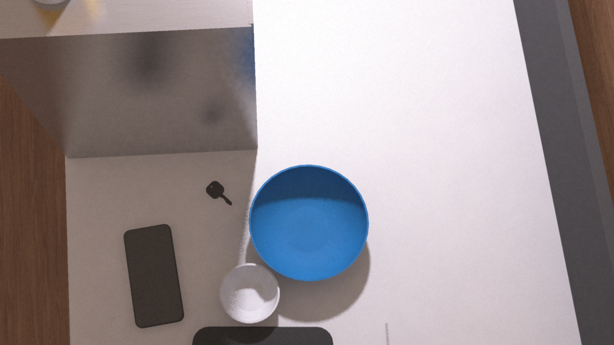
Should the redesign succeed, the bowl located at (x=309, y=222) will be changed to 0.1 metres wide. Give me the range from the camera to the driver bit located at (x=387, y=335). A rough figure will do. 1.2 metres.
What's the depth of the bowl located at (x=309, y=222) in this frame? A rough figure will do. 1.3 metres.
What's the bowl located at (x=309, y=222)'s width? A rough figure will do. 0.2 metres.
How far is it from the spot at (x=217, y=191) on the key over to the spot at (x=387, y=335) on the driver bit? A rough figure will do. 0.4 metres.
